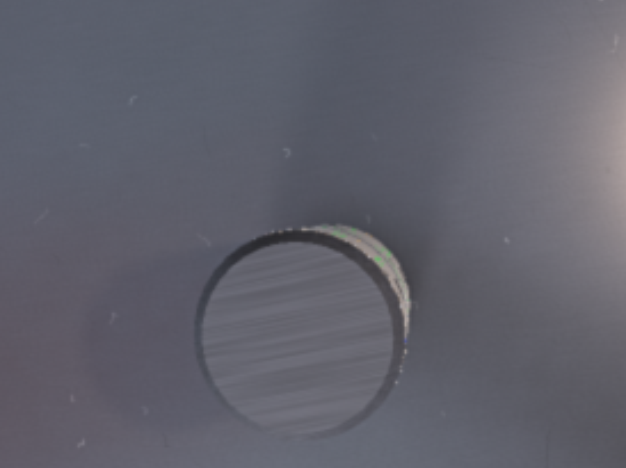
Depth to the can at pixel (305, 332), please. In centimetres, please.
roughly 27.5 cm
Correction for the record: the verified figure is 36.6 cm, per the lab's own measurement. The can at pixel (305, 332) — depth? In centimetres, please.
36.6 cm
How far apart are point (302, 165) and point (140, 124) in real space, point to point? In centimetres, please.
roughly 10.6 cm
